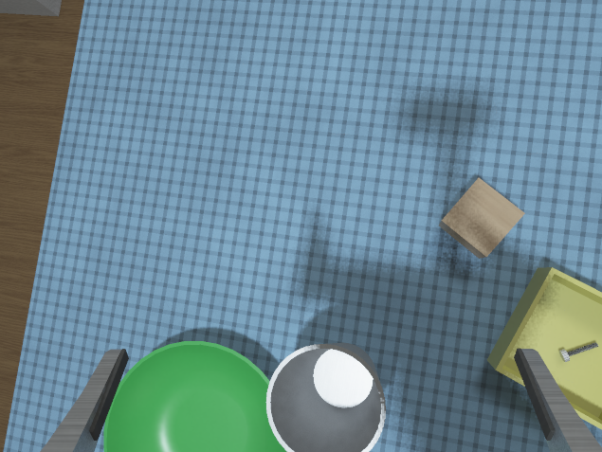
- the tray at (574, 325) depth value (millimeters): 386
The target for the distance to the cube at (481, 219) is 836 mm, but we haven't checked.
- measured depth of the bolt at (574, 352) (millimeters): 379
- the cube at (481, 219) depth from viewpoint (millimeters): 371
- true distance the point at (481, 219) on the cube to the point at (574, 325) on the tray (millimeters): 116
